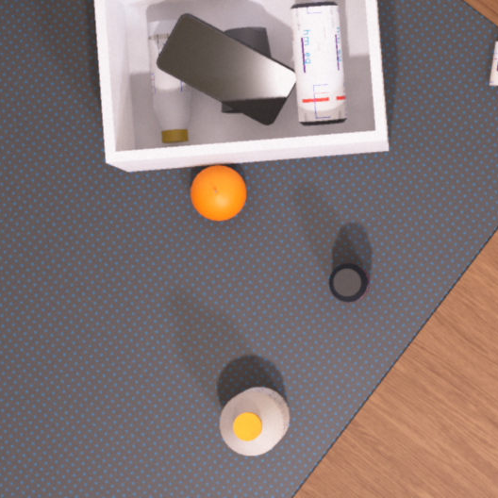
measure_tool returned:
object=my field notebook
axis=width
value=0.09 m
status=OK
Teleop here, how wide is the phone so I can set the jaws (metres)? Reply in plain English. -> It's about 0.07 m across.
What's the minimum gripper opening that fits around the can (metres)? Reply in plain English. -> Close to 0.05 m.
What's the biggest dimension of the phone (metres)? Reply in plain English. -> 0.15 m end to end.
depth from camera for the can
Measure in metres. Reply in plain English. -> Close to 2.3 m.
